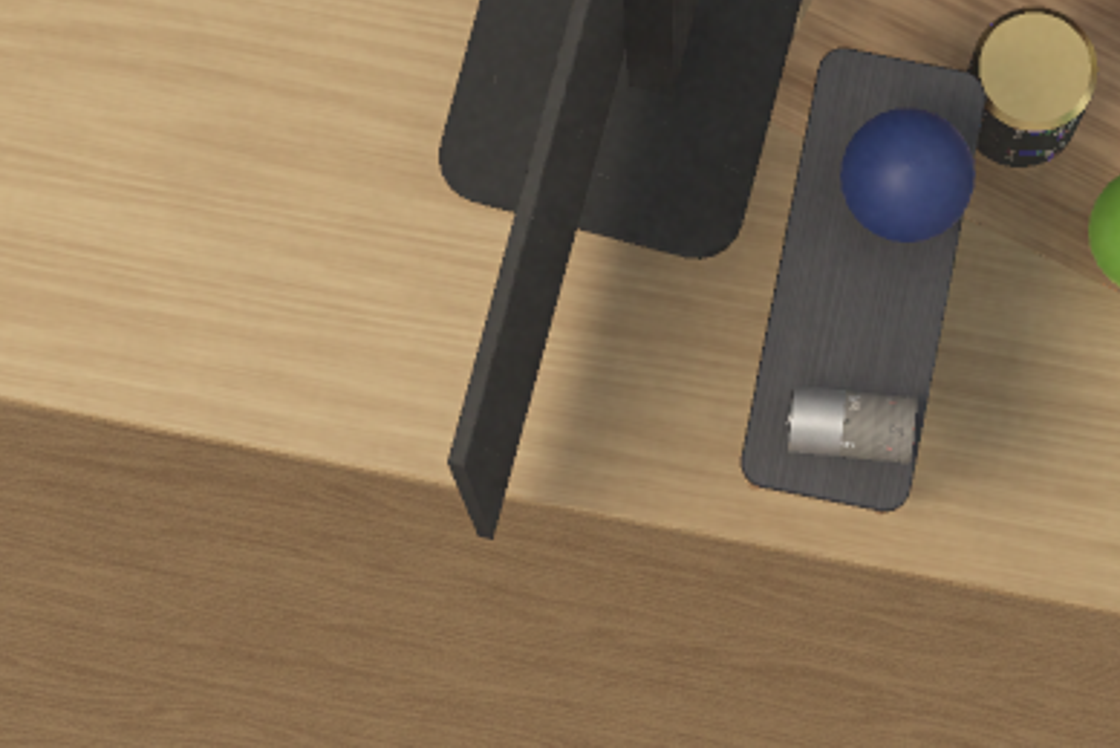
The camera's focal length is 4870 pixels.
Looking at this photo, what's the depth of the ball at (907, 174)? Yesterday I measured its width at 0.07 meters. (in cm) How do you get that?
Physical size ≈ 7.0 cm, as given
Edges: (860, 129), (954, 223)
Size in the image = √((954 - 860)² + (223 - 129)²) = 133 px
Distance from the camera = focal length × physical size / size in the image = 4870 × 7.0 / 133 = 256.3 cm
